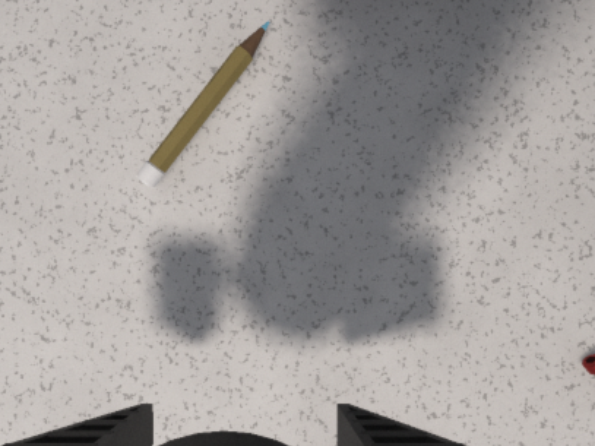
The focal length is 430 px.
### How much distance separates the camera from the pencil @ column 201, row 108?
~20.6 cm.

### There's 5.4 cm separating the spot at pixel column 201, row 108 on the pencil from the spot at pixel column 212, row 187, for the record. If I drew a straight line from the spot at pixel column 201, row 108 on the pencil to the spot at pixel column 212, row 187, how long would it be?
5.4 cm.

